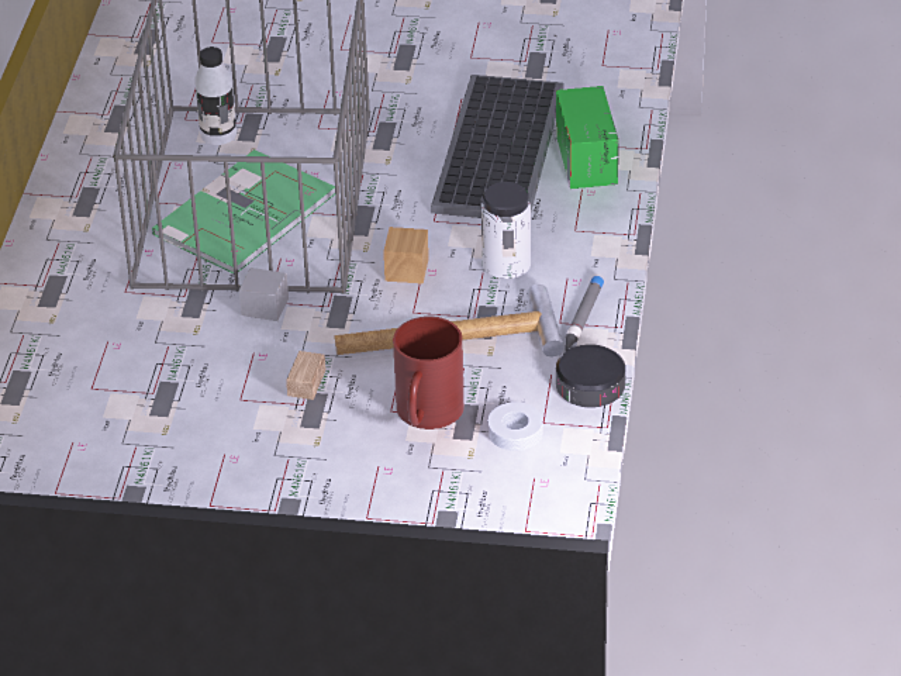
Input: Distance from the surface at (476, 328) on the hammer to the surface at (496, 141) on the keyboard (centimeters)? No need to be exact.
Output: 39 cm
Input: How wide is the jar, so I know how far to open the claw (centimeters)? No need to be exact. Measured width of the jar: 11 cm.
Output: 11 cm
